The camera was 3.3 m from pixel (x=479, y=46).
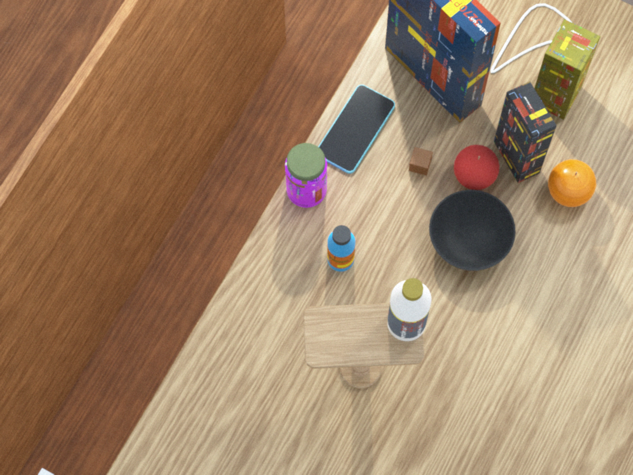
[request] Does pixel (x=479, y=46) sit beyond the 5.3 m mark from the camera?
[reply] no
